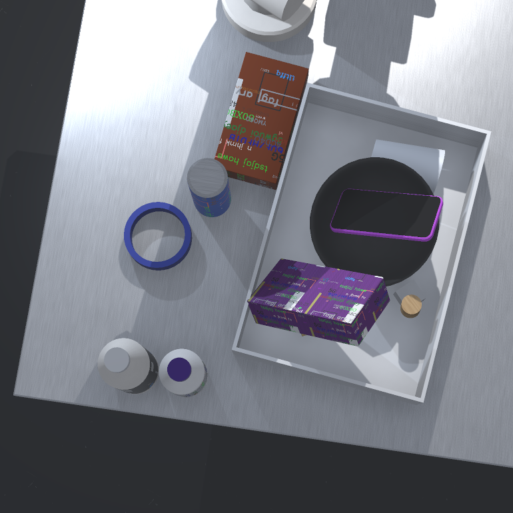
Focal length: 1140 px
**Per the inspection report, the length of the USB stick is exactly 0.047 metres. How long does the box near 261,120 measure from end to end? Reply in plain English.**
Estimated 0.18 metres.

